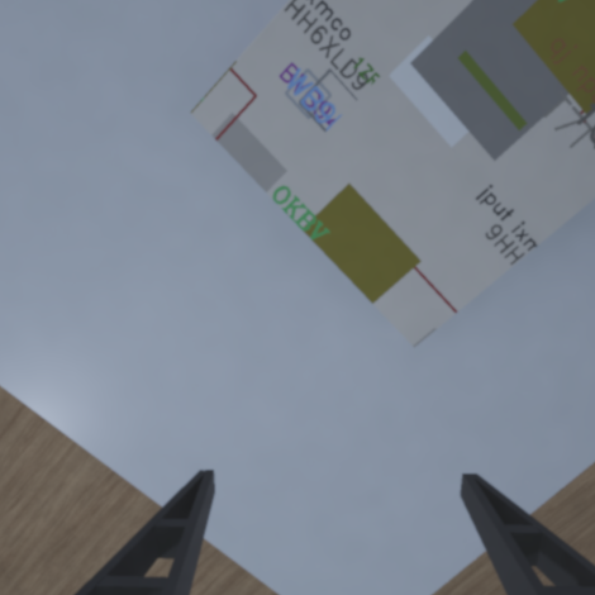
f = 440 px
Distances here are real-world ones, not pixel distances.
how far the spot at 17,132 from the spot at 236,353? 166 millimeters.
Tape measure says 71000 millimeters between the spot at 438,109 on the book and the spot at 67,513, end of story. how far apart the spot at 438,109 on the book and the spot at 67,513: That 71000 millimeters doesn't fit this picture. I'd estimate 1274 millimeters.
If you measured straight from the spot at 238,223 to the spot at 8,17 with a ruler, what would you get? 153 millimeters.
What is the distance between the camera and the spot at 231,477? 271 millimeters.
